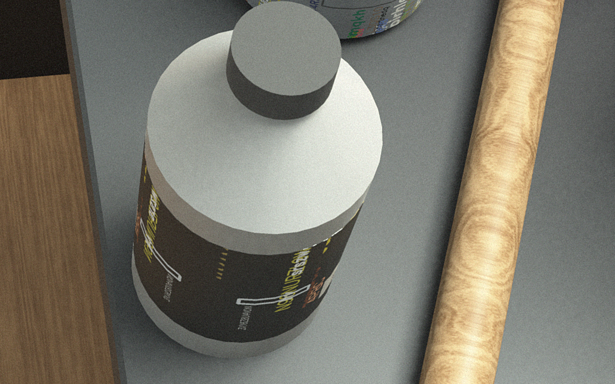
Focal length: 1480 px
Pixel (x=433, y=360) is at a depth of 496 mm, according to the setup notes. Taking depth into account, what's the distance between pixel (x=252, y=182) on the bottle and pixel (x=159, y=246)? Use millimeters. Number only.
58
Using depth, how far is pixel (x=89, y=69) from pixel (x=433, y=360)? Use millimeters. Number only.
169
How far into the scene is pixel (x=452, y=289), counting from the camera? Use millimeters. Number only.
507
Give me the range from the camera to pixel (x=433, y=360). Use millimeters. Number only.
496
